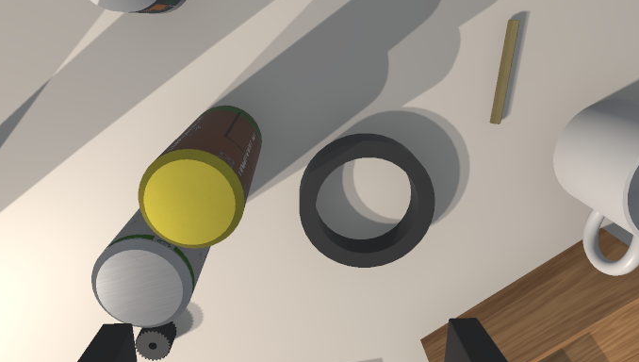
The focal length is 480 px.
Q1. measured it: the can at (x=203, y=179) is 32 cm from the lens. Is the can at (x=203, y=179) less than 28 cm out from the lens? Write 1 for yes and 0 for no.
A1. 0

